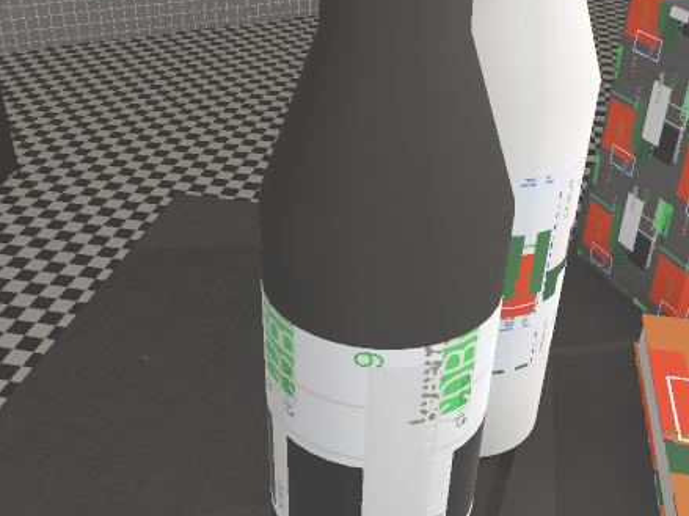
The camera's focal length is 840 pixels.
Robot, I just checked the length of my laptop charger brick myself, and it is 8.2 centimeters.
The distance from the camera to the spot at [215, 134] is 229.7 centimeters.
